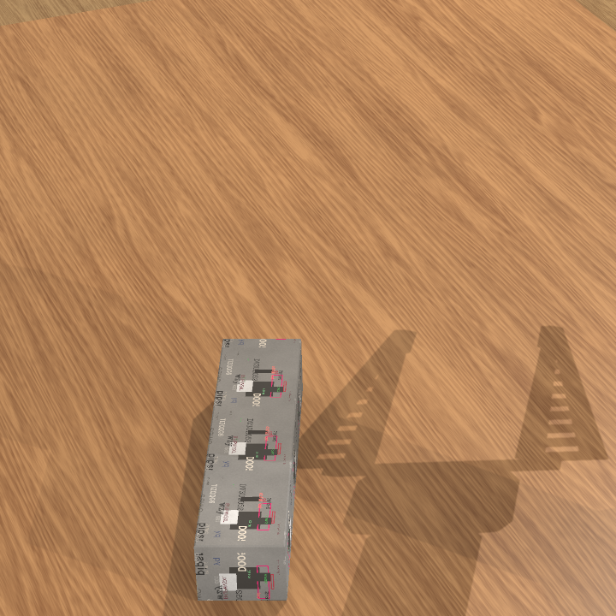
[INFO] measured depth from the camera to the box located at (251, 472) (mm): 1038
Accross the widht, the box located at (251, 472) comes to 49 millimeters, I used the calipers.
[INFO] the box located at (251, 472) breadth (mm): 49
